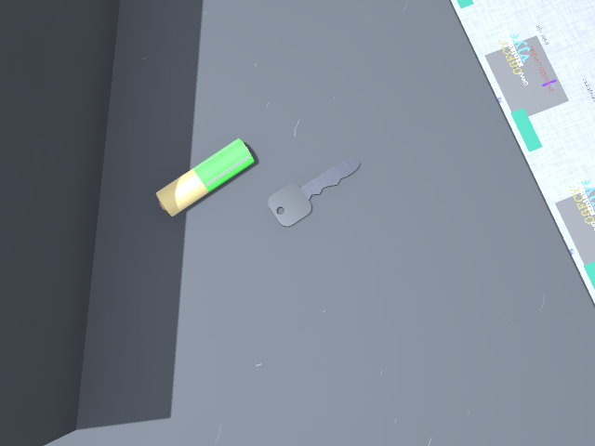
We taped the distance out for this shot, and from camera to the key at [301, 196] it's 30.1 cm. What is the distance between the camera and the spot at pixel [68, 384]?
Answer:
27.4 cm.
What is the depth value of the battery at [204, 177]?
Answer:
29.2 cm.
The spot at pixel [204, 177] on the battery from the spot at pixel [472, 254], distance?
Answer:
13.9 cm.
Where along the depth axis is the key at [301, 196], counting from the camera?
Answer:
30.1 cm.
